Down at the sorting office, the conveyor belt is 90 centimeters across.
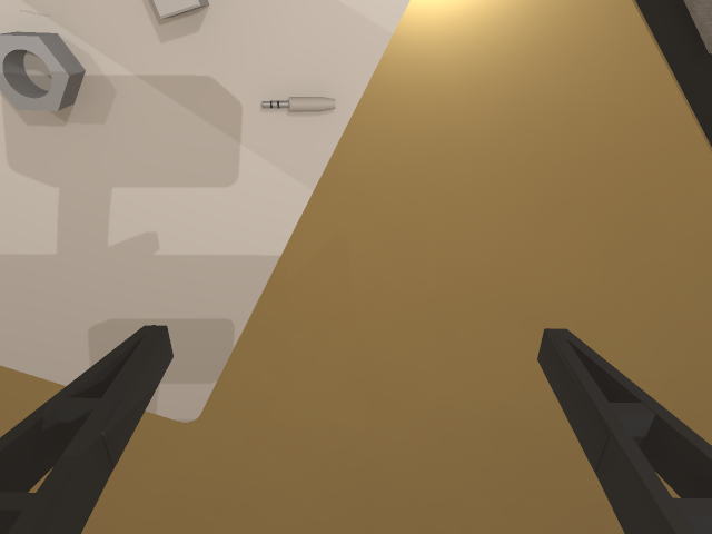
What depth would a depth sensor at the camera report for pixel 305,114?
25.1 centimeters
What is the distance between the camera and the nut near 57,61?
21.9 centimeters
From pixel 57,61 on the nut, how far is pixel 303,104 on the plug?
11.1 centimeters
